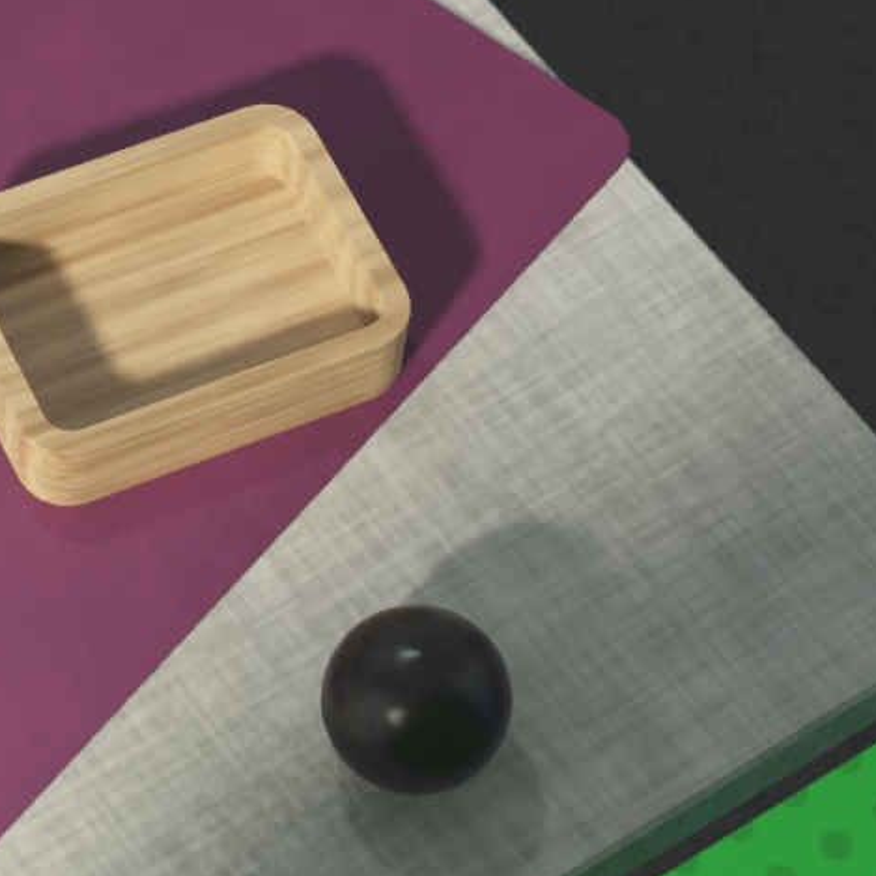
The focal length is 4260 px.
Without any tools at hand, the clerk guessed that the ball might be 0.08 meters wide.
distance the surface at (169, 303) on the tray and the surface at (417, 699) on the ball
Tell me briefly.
About 0.18 meters.
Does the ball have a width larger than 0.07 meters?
No.
